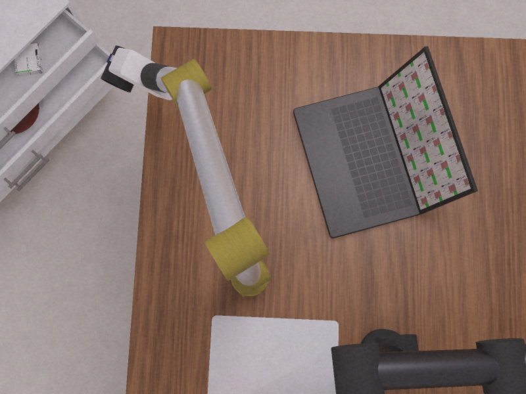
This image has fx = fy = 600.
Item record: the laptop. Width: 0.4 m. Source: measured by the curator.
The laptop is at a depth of 1.65 m.
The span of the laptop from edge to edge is 0.4 m.
